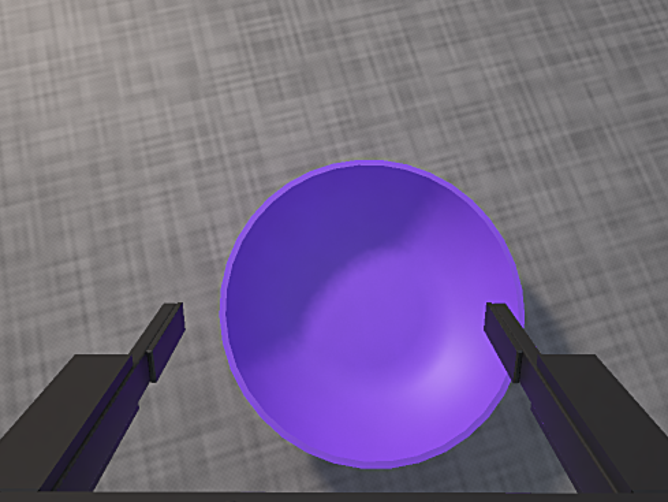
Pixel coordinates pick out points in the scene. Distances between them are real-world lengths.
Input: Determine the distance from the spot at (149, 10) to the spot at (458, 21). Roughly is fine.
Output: Roughly 0.2 m.
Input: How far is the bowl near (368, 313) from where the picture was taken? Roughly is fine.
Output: Roughly 0.28 m.
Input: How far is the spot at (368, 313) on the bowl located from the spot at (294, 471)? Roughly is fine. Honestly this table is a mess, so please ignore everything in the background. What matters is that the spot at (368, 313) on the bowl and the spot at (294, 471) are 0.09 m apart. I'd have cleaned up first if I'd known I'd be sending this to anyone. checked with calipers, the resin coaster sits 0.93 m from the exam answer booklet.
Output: 0.09 m.
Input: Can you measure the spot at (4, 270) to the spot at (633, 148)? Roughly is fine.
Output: Roughly 0.38 m.
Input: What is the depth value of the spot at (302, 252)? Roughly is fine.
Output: Roughly 0.29 m.
